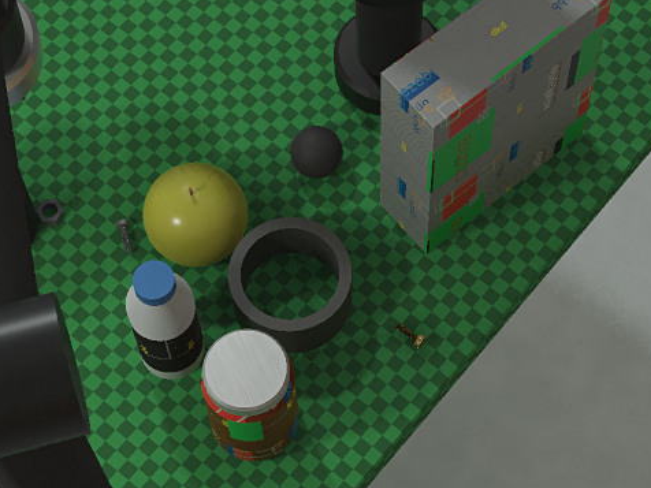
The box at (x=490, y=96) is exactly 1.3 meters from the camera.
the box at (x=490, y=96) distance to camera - 1.3 meters.
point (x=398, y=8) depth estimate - 1.4 meters.
